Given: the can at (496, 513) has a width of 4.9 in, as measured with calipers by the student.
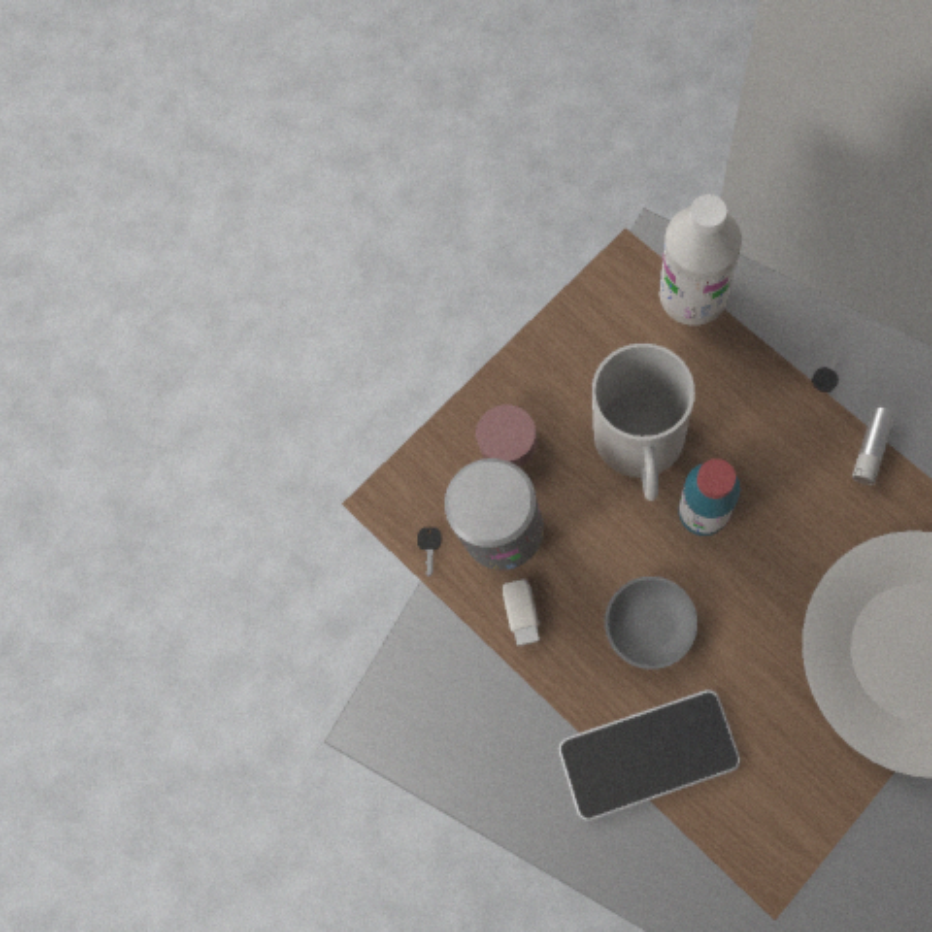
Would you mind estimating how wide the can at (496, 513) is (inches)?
4.9 in
